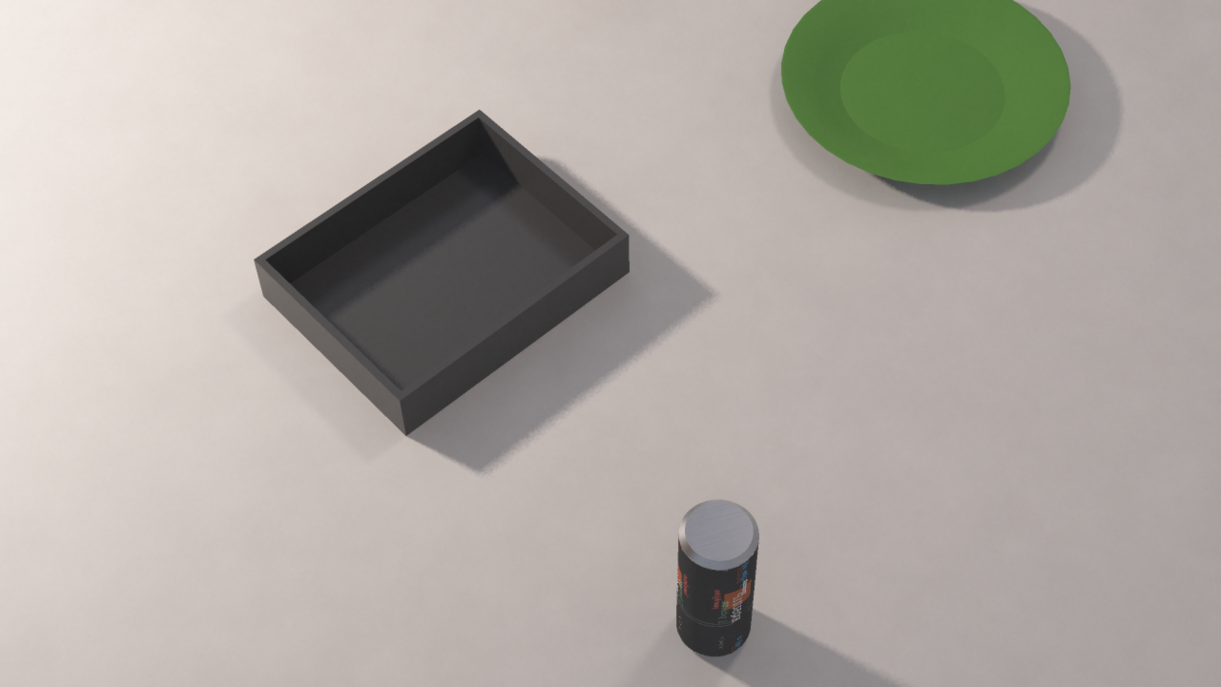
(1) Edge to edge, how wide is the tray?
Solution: Approx. 0.24 m
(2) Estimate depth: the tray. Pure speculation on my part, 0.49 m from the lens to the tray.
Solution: Approx. 1.58 m
